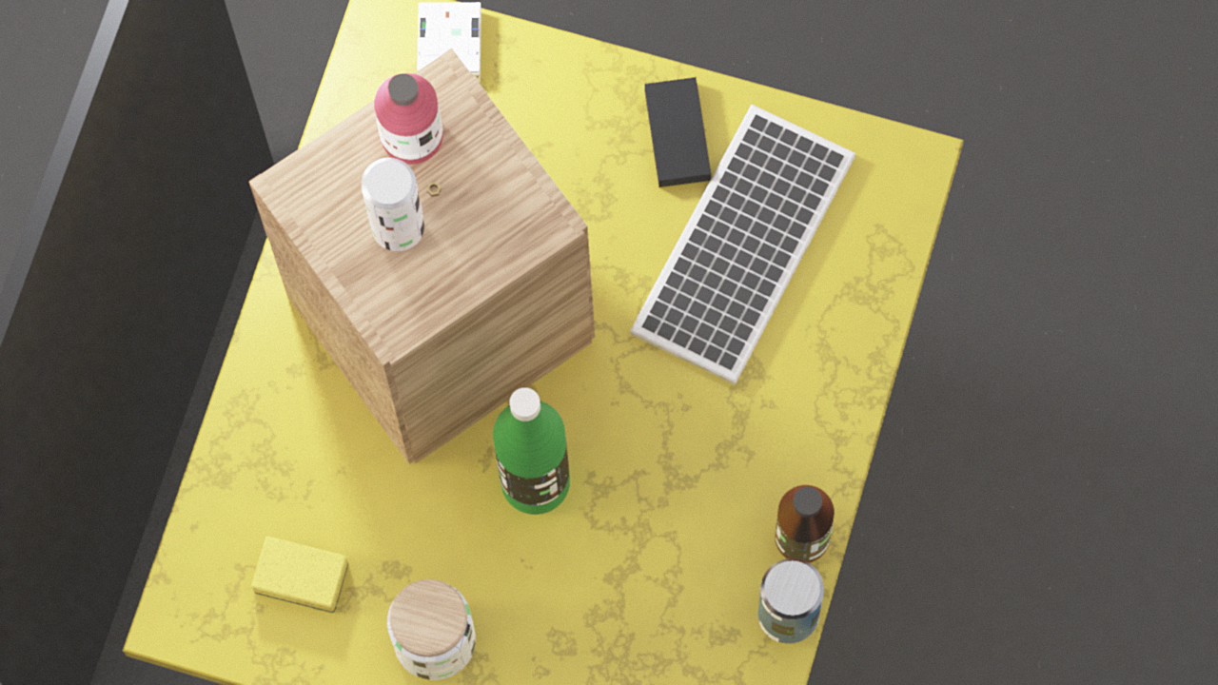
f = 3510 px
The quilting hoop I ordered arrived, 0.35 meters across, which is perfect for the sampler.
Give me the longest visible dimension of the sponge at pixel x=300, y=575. around 0.09 meters
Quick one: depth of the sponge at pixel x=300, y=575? around 3.78 meters
